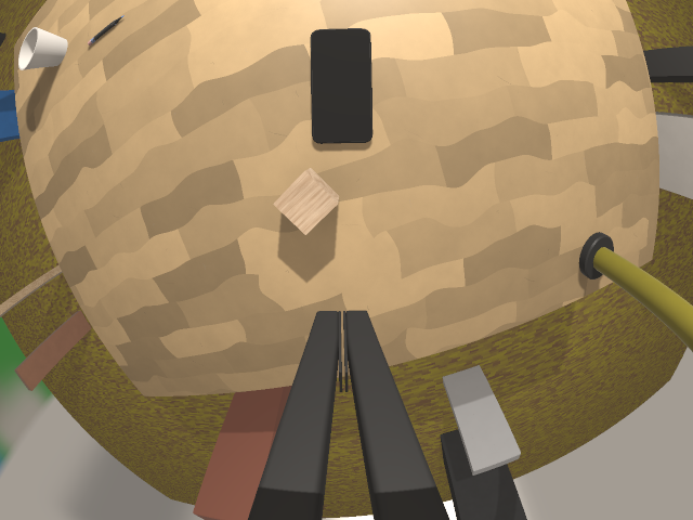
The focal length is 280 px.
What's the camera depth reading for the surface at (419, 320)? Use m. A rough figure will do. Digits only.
0.43
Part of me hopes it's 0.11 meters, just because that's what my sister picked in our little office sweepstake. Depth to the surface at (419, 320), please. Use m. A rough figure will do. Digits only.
0.43
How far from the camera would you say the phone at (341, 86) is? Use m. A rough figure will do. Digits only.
0.29
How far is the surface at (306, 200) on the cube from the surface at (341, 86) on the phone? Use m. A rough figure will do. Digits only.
0.15
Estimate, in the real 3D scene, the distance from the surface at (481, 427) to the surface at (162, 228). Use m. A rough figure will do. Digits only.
1.47
